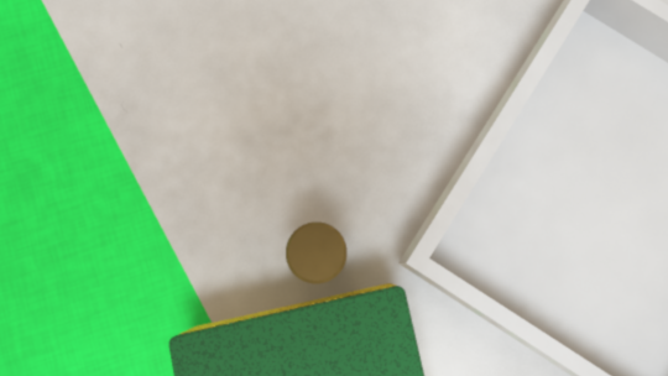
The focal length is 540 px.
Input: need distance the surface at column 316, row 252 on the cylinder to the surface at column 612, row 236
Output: 0.15 m
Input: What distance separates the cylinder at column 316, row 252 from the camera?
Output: 0.228 m
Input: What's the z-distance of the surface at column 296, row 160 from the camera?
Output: 0.271 m
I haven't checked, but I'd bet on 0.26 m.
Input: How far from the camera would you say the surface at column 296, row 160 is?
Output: 0.271 m
